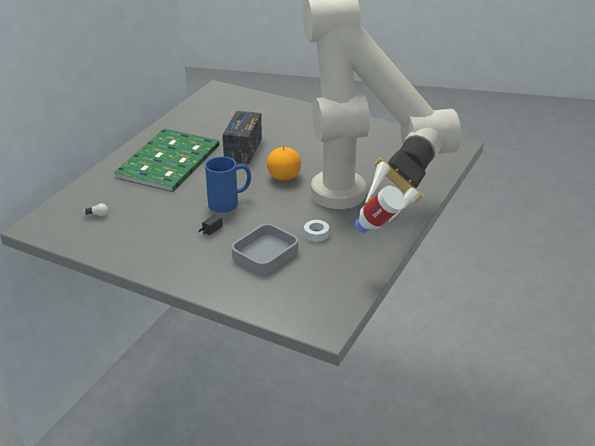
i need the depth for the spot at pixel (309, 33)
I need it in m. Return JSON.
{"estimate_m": 1.8}
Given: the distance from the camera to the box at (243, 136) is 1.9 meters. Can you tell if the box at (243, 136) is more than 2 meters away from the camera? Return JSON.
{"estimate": false}
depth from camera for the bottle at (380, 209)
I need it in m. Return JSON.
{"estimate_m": 1.5}
